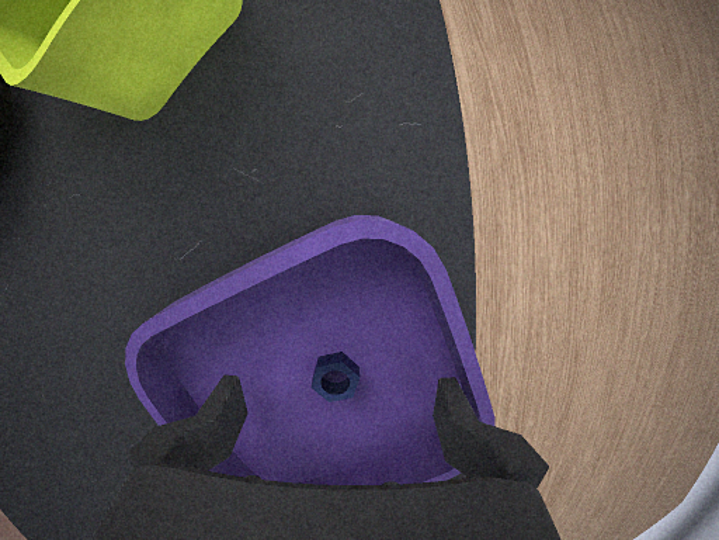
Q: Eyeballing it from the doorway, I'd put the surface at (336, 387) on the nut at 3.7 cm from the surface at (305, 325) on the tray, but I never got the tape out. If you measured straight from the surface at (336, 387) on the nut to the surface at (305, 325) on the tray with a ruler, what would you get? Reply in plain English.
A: I get 3.3 cm.
